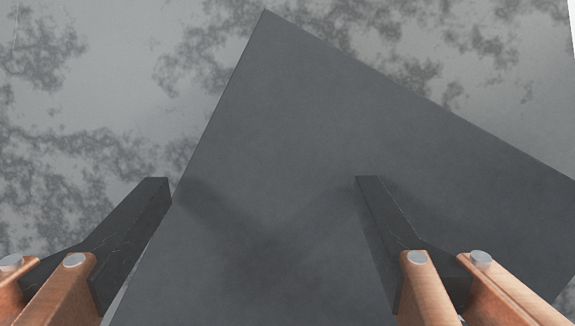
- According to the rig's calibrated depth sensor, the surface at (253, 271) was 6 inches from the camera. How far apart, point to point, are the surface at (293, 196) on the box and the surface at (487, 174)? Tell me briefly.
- Straight line: 3 inches.
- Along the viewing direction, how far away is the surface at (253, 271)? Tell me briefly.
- 6 inches.
